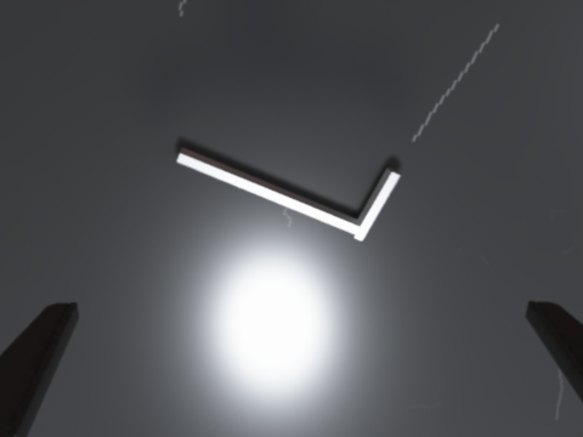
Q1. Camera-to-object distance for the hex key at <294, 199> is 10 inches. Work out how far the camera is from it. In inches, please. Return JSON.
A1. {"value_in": 10}

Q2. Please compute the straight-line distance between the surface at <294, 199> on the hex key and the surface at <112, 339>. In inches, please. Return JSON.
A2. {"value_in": 4}

